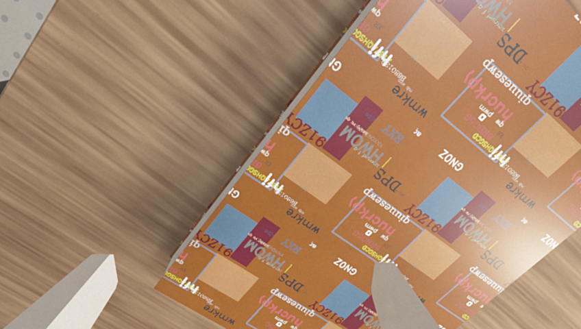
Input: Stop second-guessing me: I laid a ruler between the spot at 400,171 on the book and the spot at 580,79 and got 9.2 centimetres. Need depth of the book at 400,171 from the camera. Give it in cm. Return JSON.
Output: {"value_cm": 18.5}
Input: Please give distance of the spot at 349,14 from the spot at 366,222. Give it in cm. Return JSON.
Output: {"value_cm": 11}
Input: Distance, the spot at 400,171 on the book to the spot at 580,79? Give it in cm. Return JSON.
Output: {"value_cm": 9.2}
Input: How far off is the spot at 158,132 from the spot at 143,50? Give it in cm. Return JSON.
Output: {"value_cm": 4.6}
